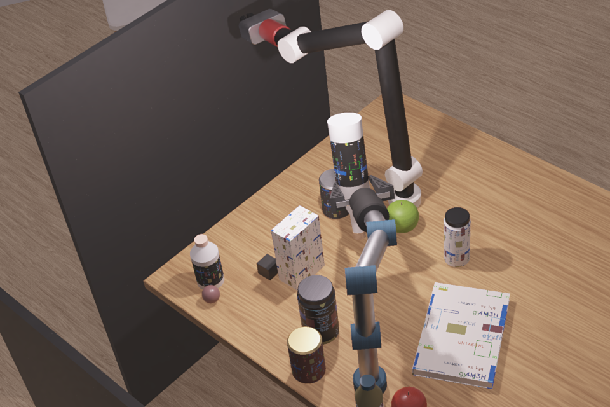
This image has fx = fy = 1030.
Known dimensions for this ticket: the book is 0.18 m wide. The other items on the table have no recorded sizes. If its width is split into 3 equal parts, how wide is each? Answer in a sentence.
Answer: It works out to 0.06 m.
